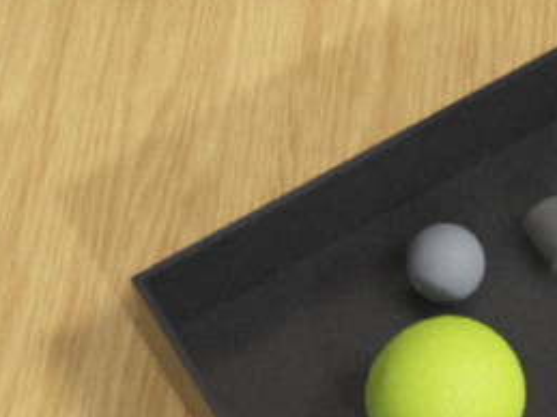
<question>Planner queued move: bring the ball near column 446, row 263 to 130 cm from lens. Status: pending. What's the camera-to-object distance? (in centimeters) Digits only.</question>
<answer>98</answer>
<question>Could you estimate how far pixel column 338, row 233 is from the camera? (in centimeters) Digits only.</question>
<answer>103</answer>
